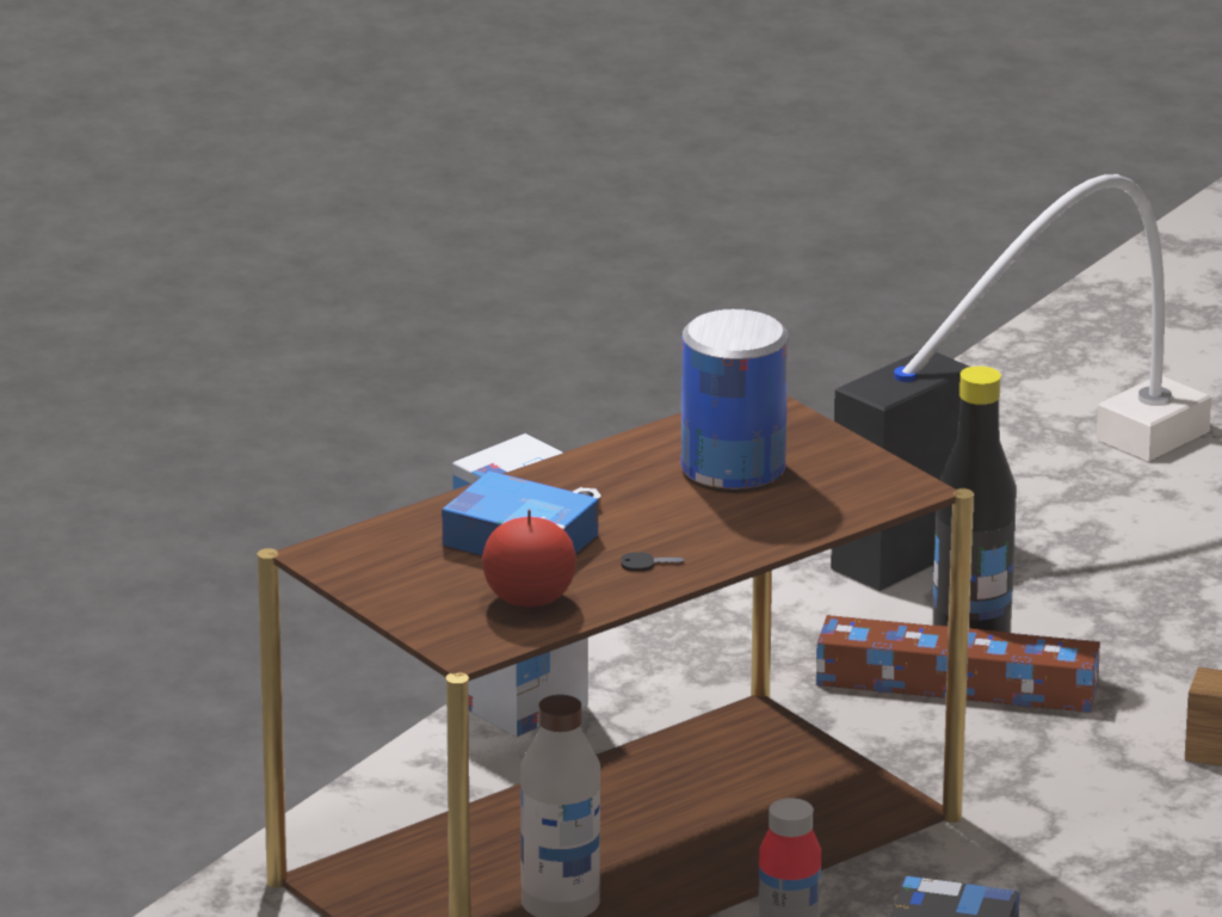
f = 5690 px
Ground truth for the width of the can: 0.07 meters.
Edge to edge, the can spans 0.07 meters.
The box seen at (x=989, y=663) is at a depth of 4.05 meters.
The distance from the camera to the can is 3.77 meters.
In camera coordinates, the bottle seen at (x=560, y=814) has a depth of 3.75 meters.
